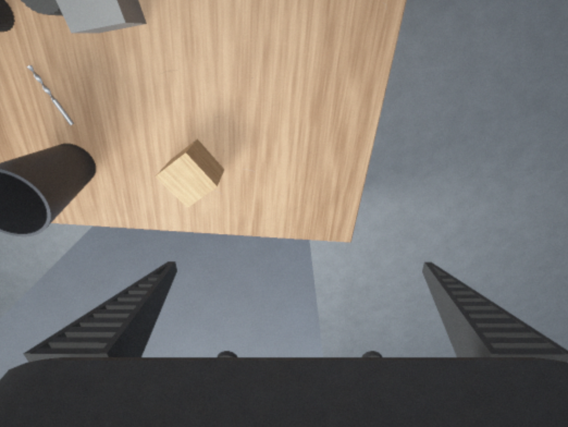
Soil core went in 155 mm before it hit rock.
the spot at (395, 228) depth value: 1392 mm
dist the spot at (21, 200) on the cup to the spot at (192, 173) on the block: 188 mm
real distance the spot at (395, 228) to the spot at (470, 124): 513 mm
